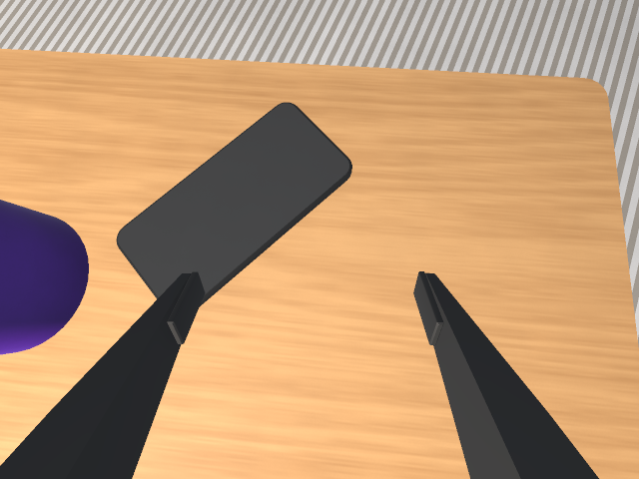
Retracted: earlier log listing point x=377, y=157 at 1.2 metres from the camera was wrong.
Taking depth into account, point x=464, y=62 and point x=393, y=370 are 0.216 metres apart.
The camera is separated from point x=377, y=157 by 0.206 metres.
